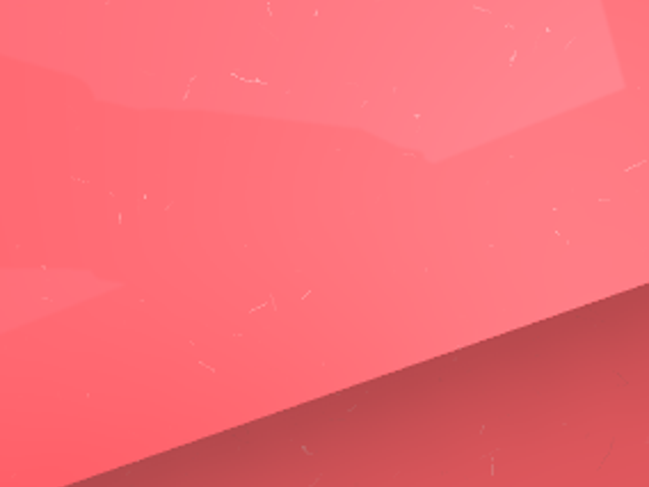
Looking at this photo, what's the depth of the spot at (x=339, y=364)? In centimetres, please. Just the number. 14.6
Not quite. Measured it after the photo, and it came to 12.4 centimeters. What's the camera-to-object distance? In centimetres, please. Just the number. 12.4
